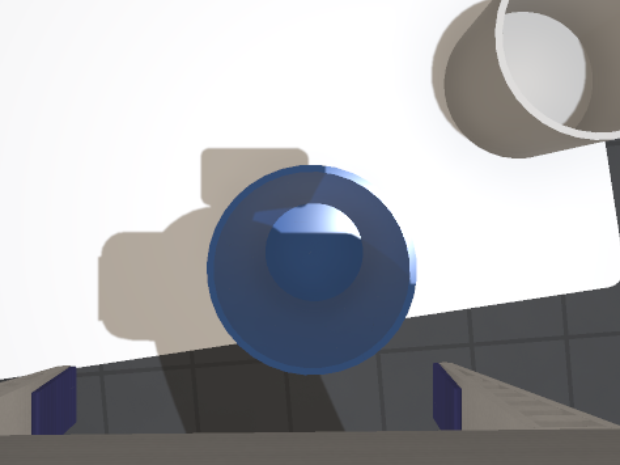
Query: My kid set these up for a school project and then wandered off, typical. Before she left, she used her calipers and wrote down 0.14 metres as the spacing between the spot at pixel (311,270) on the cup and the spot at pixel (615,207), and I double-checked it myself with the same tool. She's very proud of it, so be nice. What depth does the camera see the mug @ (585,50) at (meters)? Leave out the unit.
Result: 0.215
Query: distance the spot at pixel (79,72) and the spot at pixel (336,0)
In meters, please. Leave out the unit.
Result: 0.123
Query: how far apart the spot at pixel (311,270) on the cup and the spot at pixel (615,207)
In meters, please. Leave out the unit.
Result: 0.14
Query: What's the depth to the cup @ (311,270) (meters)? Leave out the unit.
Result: 0.224
